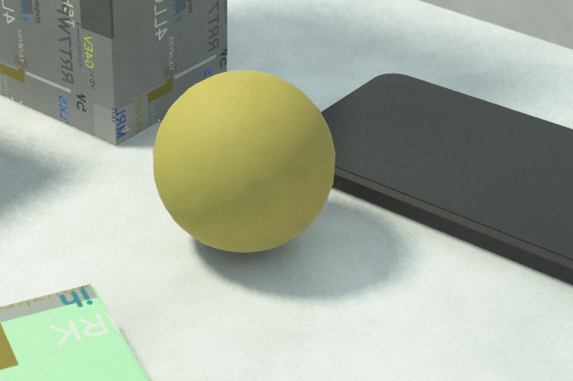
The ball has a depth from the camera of 319 millimeters.
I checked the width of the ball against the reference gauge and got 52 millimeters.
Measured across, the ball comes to 52 millimeters.
